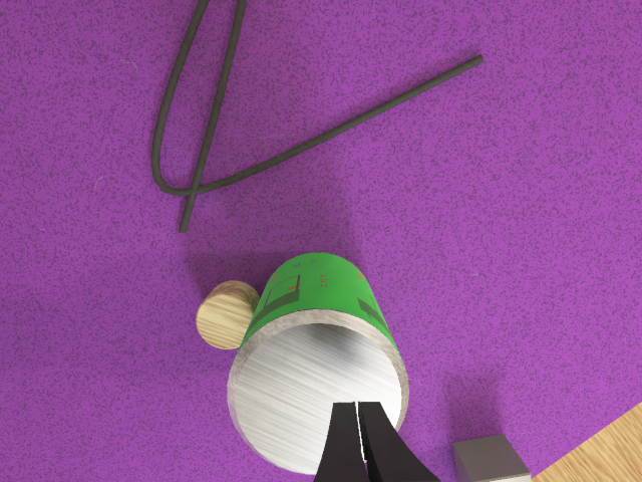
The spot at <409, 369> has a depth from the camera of 26.9 centimetres.
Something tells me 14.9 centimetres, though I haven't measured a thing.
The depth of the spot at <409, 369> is 26.9 centimetres.
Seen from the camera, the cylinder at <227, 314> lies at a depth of 23.1 centimetres.
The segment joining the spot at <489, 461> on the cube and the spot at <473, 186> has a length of 18.4 centimetres.
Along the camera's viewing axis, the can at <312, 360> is 14.8 centimetres out.
